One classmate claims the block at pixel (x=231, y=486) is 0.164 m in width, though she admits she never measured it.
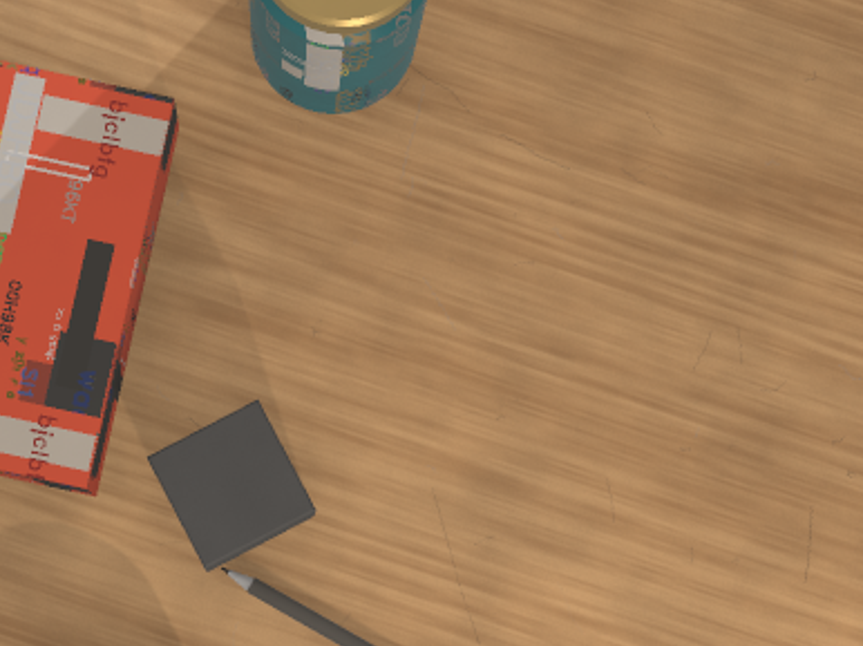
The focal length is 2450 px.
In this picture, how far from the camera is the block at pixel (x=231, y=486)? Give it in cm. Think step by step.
Physical size ≈ 4.9 cm
Edge pixels: (178, 513), (287, 457)
Apparent size = √((287 - 178)² + (513 - 457)²) = 123 px
Depth = focal length × physical size / apparent size = 2450 × 4.9 / 123 = 97.6 cm
